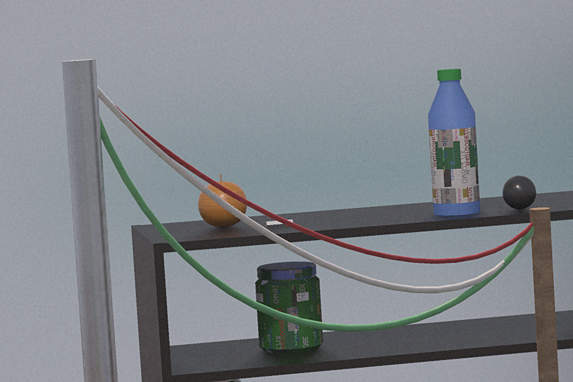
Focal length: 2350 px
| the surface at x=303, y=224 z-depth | 9.7 ft |
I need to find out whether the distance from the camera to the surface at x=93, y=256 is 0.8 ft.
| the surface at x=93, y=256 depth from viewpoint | 4.4 ft |
